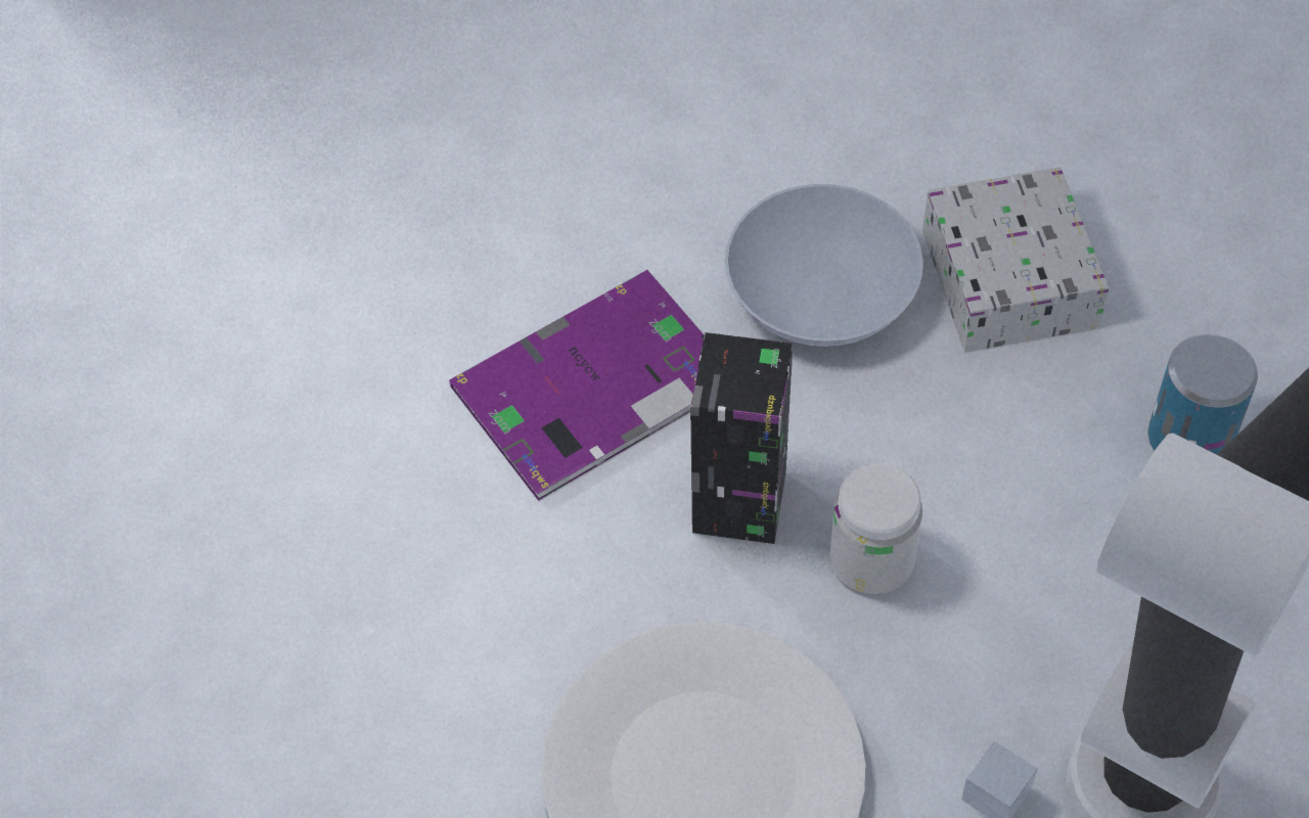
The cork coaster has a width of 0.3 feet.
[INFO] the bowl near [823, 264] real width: 0.6 feet.
